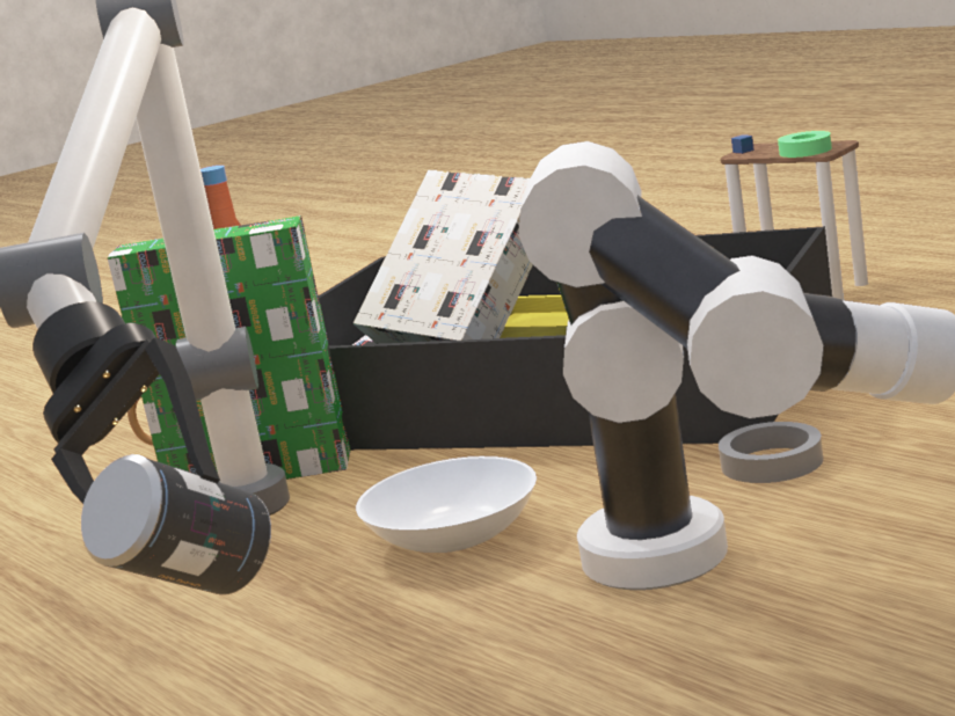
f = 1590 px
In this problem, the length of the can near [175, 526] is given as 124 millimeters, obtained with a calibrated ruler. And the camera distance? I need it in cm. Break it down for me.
True span = 12.4 cm (as stated)
Opposite edges: (86, 498), (264, 558)
Span in pixels = √((264 − 86)² + (558 − 498)²) = 188 px
Depth = focal length × true span ÷ span in pixels = 1590 × 12.4 ÷ 188 = 104.9 cm
